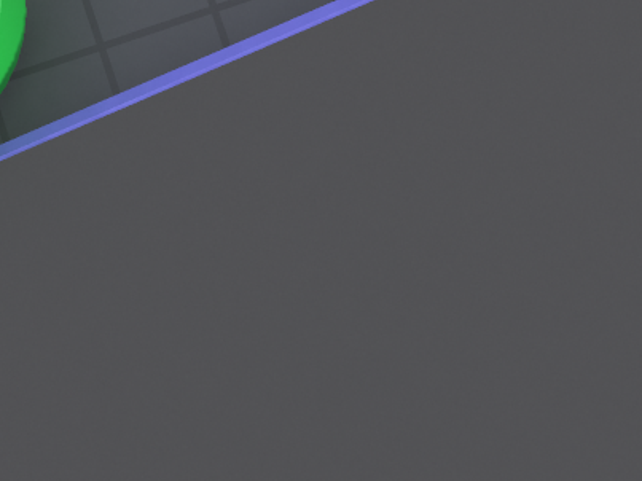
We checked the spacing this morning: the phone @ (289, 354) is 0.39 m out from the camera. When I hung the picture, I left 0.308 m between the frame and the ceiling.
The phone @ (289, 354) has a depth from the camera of 0.39 m.
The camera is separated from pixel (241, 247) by 0.391 m.
